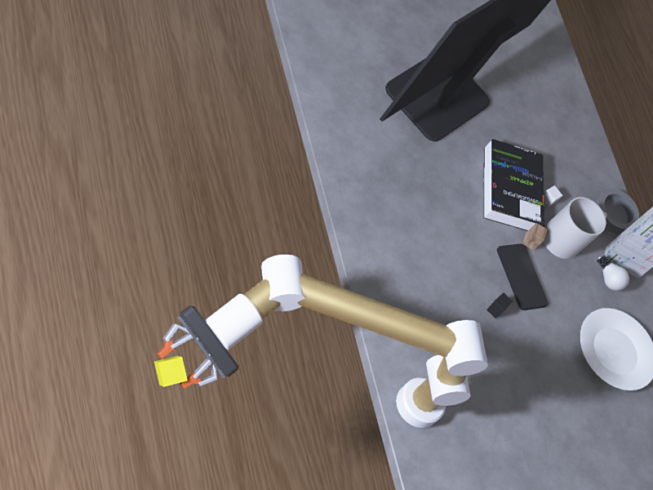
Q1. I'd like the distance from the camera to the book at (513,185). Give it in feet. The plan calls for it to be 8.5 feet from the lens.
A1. 9.5 feet

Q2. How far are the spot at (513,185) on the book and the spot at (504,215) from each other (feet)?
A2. 0.3 feet

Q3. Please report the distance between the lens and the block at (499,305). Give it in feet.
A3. 8.9 feet

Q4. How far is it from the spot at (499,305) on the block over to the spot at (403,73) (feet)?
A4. 1.9 feet

